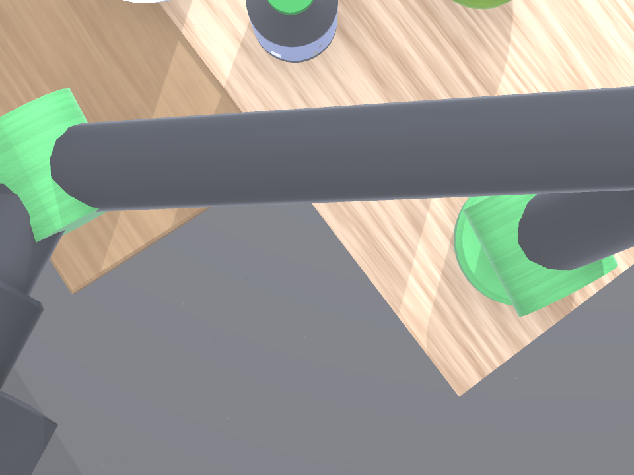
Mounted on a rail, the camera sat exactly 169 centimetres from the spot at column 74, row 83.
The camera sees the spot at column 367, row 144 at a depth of 132 centimetres.
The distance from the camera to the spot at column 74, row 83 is 169 centimetres.
